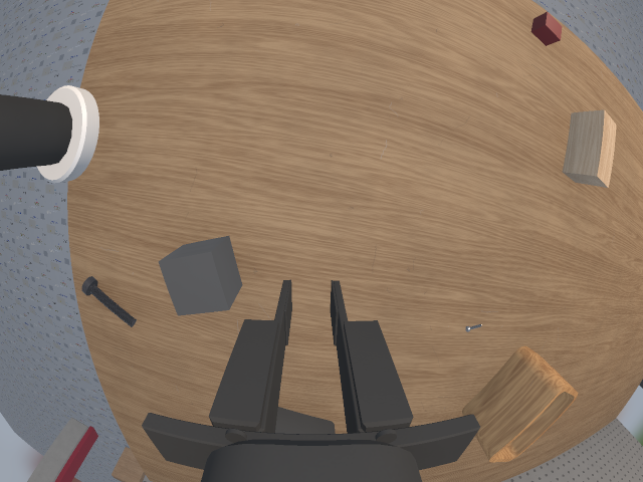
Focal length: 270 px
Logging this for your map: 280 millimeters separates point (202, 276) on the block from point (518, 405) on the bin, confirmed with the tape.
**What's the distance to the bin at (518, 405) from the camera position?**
170 millimeters

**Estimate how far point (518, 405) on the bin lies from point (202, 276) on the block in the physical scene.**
280 millimeters

